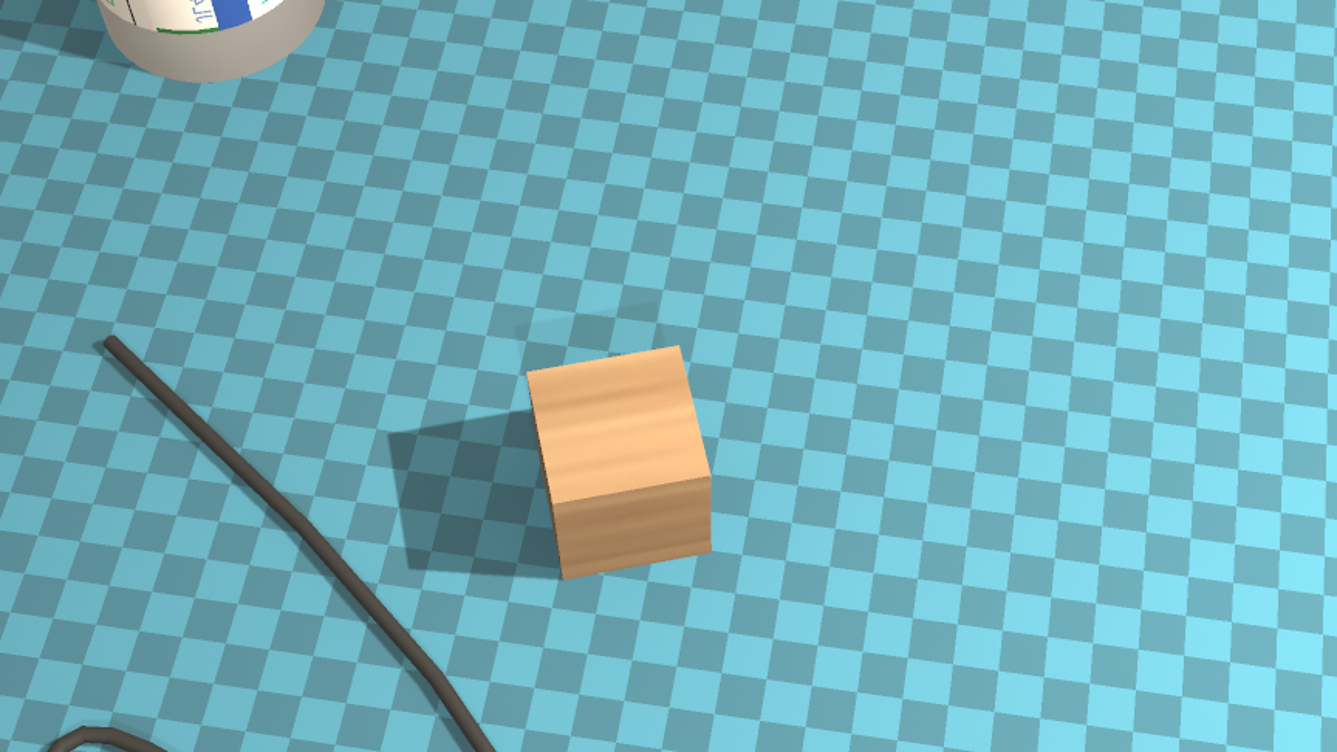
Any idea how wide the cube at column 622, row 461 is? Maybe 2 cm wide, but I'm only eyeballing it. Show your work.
Distance ≈ 37.4 cm
Edges: (544, 476), (703, 446)
Size in the image = √((703 − 544)² + (476 − 446)²) = 162 px
Focal length ≈ 2110 px
Real size = distance × size in the image / focal length = 37.4 × 162 / 2110 = 2.9 cm
